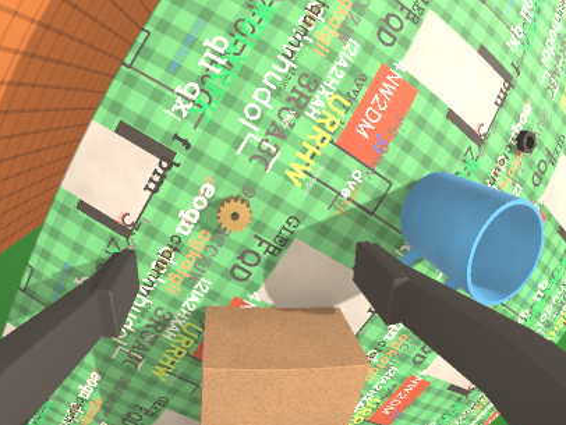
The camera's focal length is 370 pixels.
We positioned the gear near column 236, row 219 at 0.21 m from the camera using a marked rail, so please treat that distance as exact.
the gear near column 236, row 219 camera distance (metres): 0.21
